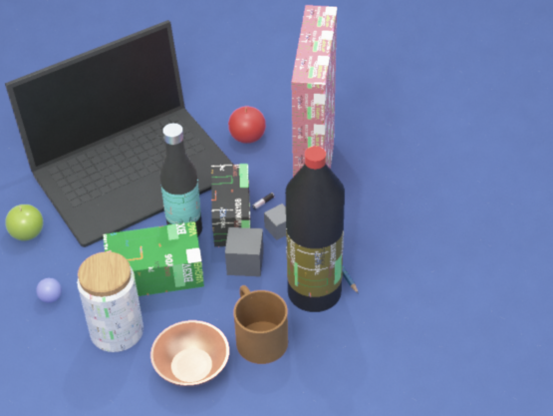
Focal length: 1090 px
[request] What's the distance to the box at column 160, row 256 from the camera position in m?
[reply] Estimated at 1.74 metres.
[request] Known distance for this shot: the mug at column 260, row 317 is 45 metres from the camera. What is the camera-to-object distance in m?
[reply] About 1.71 metres, going by the photo. Is 45 metres a typo?
